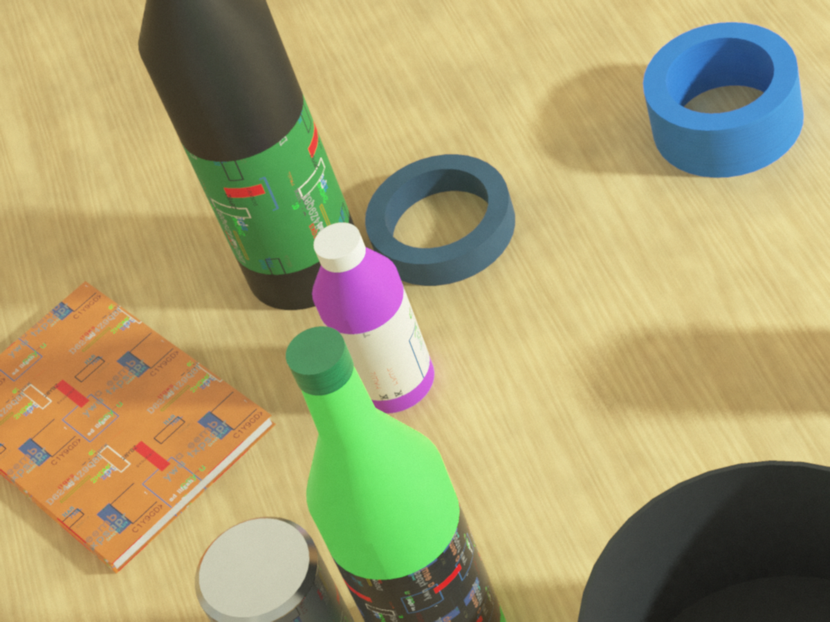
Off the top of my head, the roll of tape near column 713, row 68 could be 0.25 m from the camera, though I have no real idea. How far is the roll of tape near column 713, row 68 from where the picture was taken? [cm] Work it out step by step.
Real span ≈ 10.5 cm
Endpoints: (648, 112), (800, 87)
Span in pixels = √((800 − 648)² + (112 − 87)²) = 154 px
Focal length ≈ 1910 px
Distance = focal length × real span ÷ span in pixels = 1910 × 10.5 ÷ 154 = 130.2 cm
